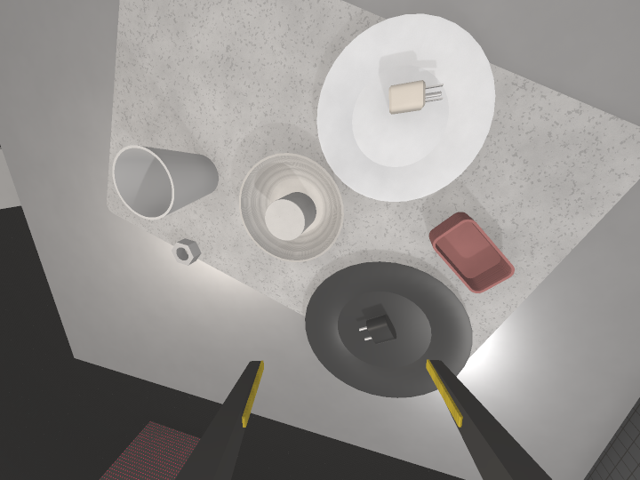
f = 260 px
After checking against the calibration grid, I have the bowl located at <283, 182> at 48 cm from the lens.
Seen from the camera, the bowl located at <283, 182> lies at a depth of 48 cm.
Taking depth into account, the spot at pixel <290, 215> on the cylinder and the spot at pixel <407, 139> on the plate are 22 cm apart.
